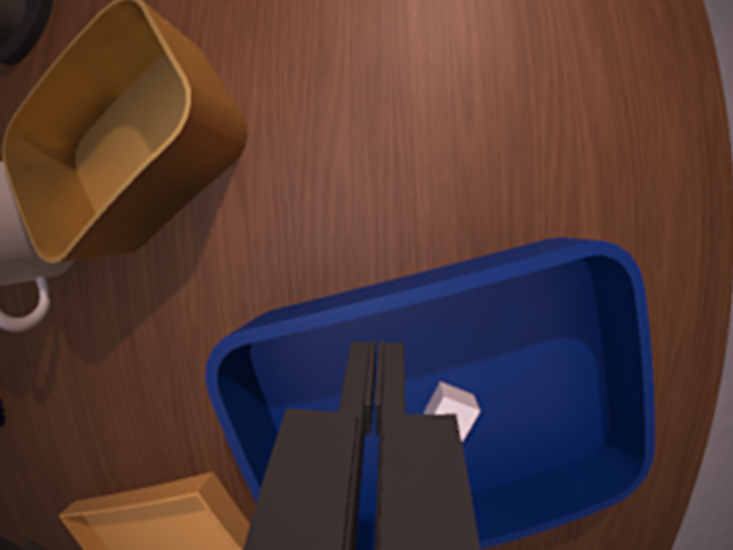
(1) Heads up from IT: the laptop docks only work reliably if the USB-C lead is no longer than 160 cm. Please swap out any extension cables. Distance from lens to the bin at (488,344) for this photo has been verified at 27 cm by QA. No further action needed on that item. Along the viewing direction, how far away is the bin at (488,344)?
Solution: 27 cm
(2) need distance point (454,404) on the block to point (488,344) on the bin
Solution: 5 cm
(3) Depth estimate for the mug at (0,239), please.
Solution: 20.2 cm
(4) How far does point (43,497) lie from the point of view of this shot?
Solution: 34.6 cm
